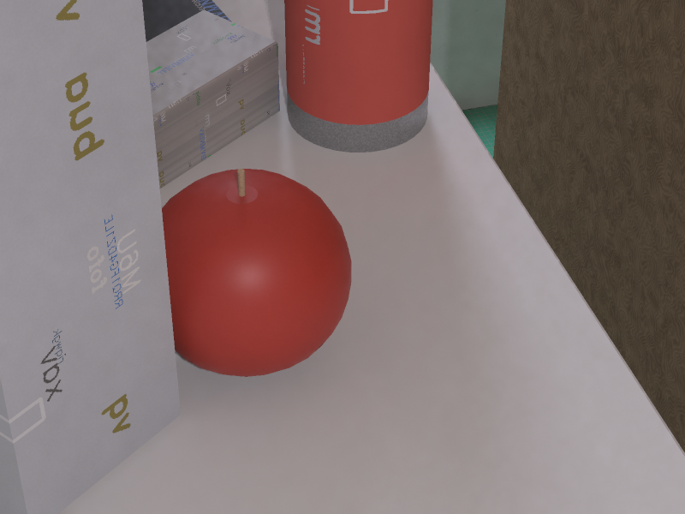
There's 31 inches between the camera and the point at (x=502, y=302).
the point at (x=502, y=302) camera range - 31 inches
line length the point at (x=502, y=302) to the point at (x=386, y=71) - 6.4 inches
